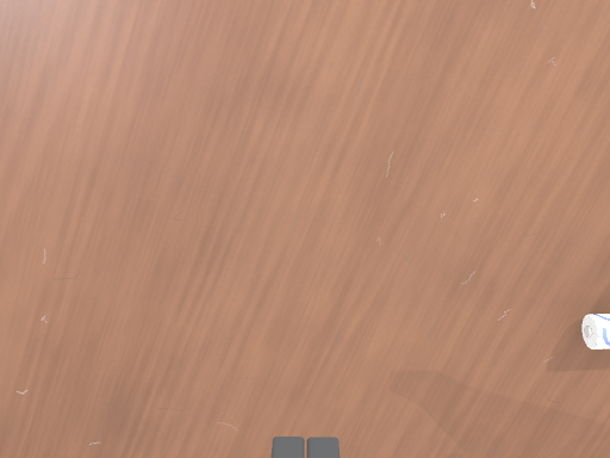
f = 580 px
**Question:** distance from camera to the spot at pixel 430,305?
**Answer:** About 24.2 centimetres from the camera.

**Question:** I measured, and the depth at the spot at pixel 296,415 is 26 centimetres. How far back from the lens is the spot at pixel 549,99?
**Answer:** The camera is 21.8 centimetres from the spot at pixel 549,99.

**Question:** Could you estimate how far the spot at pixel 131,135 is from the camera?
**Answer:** It's 21.9 centimetres away.

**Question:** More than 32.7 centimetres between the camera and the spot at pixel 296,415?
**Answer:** No.

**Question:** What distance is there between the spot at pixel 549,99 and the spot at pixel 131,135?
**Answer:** I get 15.8 centimetres.

